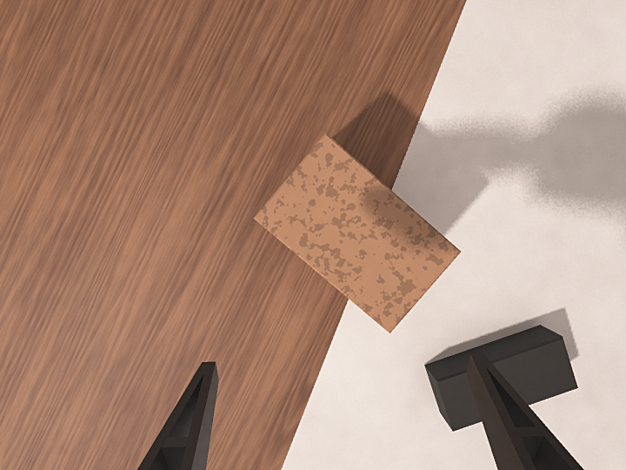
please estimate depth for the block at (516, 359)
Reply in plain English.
Around 271 millimetres.
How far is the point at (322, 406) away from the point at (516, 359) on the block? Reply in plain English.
Roughly 118 millimetres in a straight line.
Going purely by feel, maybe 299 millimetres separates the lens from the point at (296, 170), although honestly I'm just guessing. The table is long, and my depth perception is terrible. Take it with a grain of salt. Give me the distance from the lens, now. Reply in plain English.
That's 211 millimetres.
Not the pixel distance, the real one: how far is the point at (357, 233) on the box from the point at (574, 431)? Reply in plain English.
Somewhere around 213 millimetres.
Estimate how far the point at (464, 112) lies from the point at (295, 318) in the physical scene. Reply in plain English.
About 161 millimetres apart.
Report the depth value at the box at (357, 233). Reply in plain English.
214 millimetres from the camera.
